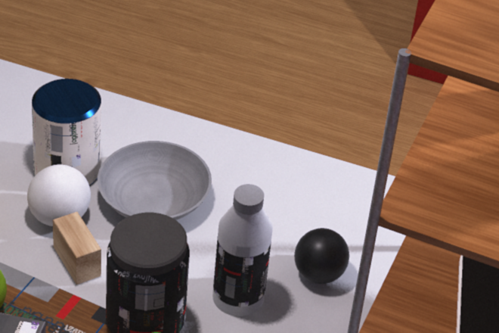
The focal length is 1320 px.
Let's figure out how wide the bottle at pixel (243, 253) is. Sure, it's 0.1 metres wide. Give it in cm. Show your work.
Real size ≈ 10.0 cm (from the question)
There's nothing to calculate: the width is 10.0 cm.
